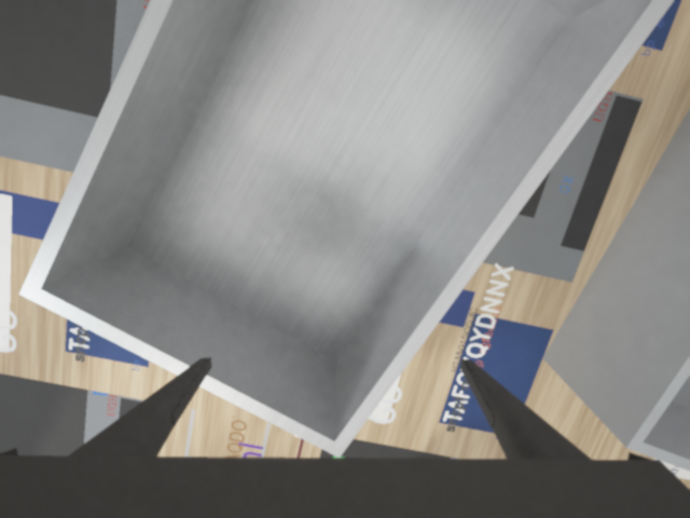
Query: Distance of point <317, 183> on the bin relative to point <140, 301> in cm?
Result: About 11.7 cm apart.
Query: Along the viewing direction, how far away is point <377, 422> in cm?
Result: 30.1 cm, roughly.
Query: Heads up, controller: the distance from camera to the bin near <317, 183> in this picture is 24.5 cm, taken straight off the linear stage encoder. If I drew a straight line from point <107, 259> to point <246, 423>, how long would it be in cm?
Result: 14.3 cm
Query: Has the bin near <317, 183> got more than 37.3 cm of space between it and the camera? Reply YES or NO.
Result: NO
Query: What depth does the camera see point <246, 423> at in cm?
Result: 29.1 cm from the camera.
